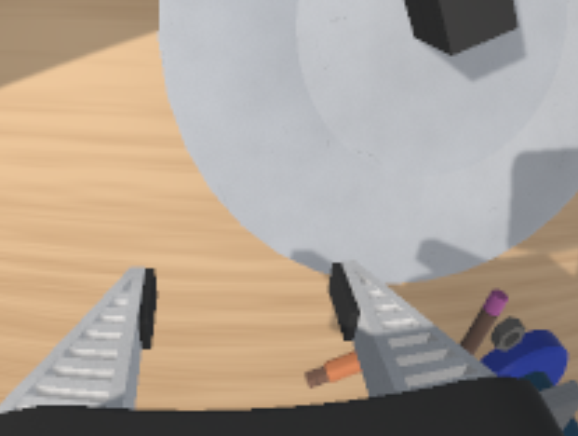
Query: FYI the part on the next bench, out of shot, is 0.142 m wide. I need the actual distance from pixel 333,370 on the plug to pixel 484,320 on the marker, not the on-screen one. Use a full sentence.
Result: Taking depth into account, pixel 333,370 on the plug and pixel 484,320 on the marker are 0.091 m apart.
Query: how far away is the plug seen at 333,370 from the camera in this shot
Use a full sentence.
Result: The z-distance from the camera to the plug seen at 333,370 is 0.253 m.
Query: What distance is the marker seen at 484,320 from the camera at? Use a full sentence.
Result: Along the camera's viewing axis, the marker seen at 484,320 is 0.259 m out.
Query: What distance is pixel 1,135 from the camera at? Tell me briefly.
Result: Pixel 1,135 is at a depth of 0.159 m.
